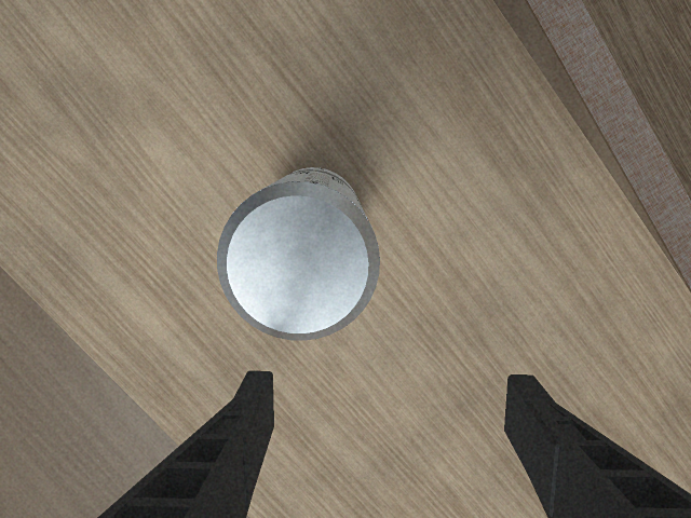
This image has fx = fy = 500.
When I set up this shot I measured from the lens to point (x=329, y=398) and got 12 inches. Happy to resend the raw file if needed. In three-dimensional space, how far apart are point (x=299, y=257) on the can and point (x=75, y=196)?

7.3 inches

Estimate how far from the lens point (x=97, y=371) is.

11.7 inches

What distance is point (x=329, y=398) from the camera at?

12 inches

